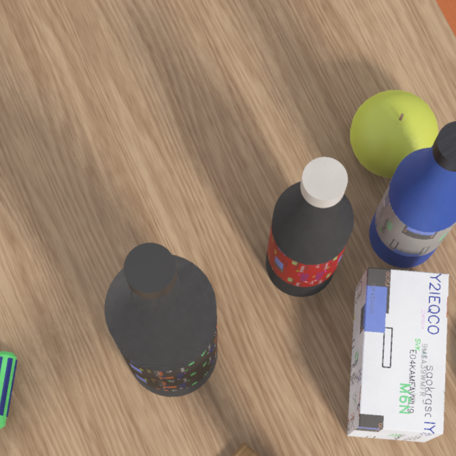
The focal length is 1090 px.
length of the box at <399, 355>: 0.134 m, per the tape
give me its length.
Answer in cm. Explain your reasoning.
True size = 13.4 cm (from the question)
No estimate is needed, so the answer is 13.4 cm.
